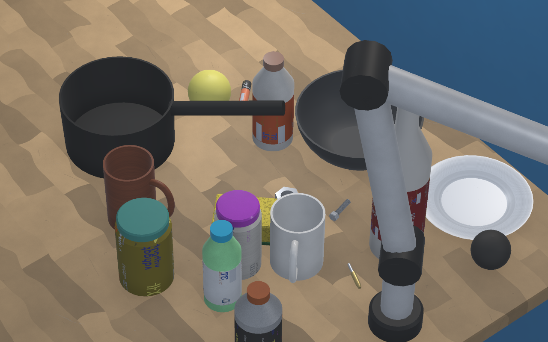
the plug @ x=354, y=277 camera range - 7.7 feet
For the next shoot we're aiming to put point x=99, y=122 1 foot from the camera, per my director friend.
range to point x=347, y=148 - 8.3 feet
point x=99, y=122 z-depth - 8.4 feet
